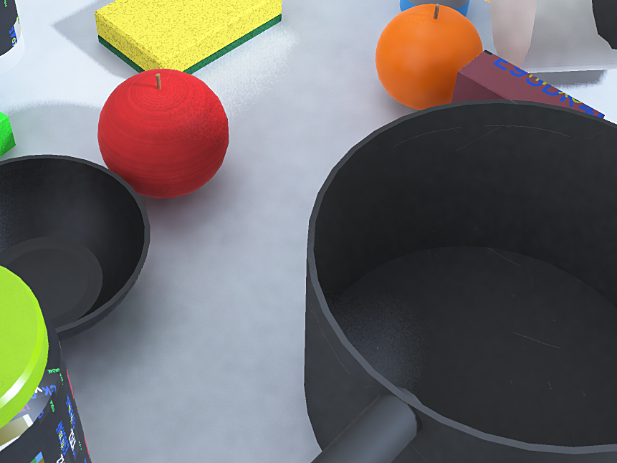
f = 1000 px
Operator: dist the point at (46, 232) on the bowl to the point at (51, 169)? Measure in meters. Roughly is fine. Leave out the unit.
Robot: 0.04
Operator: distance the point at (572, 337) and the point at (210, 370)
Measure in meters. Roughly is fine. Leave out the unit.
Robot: 0.2
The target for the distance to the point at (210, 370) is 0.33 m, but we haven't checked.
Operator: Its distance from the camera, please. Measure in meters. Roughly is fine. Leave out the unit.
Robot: 0.54
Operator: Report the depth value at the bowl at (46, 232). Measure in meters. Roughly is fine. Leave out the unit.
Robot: 0.59
